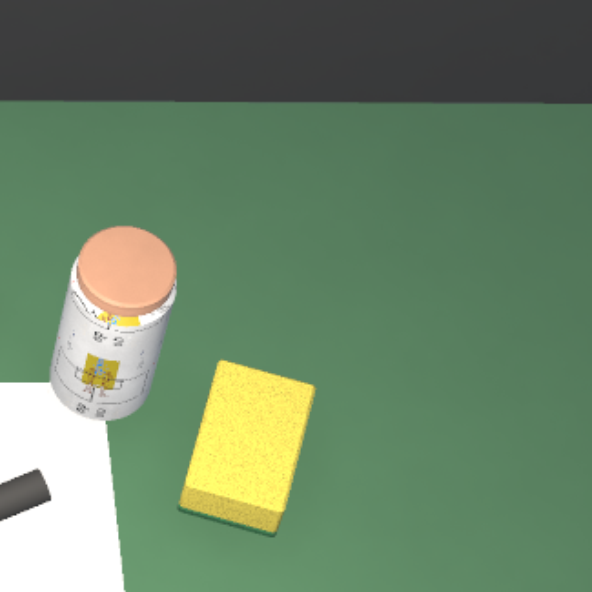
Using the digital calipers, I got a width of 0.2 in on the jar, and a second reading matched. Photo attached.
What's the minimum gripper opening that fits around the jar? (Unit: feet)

Roughly 0.2 ft. The 0.2 in figure must have the wrong number or unit.

